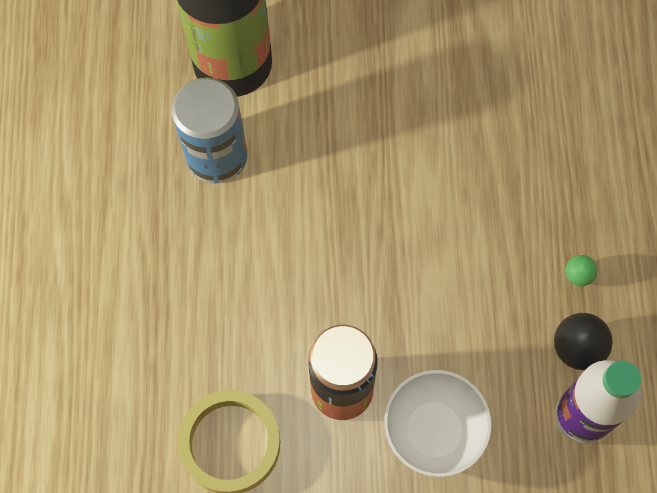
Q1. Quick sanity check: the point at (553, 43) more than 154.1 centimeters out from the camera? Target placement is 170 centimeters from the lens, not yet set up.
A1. Nope.

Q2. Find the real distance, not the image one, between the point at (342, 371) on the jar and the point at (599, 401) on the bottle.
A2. Approximately 22.5 centimeters.

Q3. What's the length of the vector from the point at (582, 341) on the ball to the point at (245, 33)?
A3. Approximately 44.8 centimeters.

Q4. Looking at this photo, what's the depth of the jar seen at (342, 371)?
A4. Approximately 99.4 centimeters.

